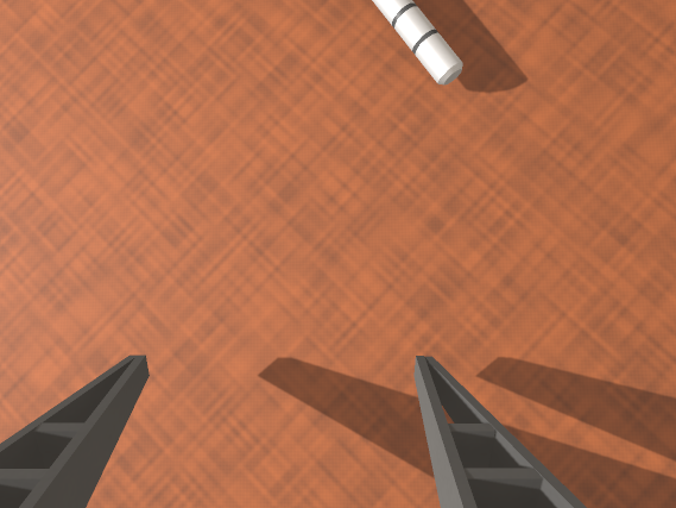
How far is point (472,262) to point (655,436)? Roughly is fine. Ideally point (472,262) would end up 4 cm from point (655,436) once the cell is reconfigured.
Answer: ~5 cm
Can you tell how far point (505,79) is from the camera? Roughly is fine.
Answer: ~10 cm
